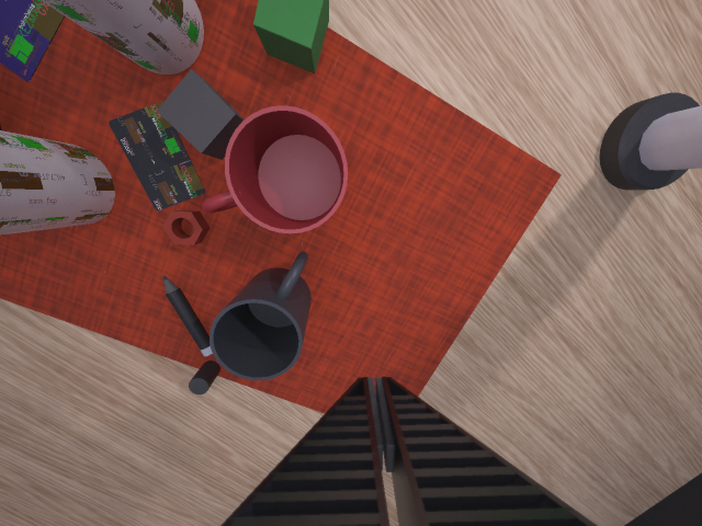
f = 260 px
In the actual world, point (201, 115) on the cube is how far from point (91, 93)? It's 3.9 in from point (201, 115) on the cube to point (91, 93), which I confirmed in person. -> 3.9 in
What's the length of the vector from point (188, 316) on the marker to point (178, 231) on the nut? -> Around 2.9 in
